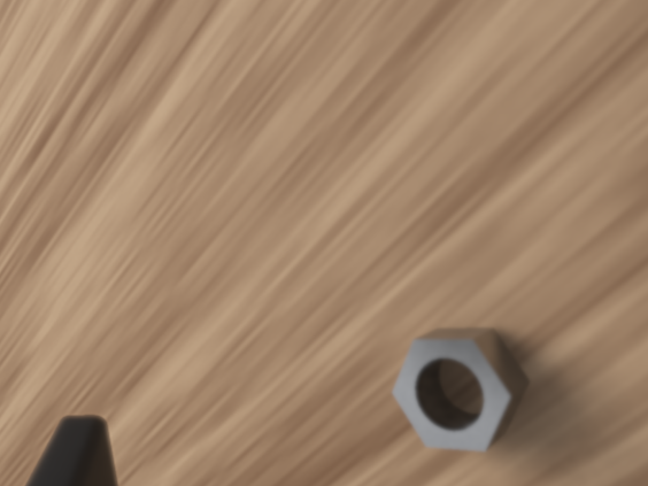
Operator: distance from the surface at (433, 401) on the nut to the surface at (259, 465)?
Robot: 0.042 m
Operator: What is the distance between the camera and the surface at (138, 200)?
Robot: 0.155 m
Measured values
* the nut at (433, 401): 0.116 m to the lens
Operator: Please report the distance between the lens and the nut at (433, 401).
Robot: 0.116 m
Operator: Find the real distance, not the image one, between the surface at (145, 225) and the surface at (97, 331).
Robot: 0.027 m
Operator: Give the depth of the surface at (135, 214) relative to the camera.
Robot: 0.151 m
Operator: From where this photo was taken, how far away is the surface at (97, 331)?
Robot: 0.161 m
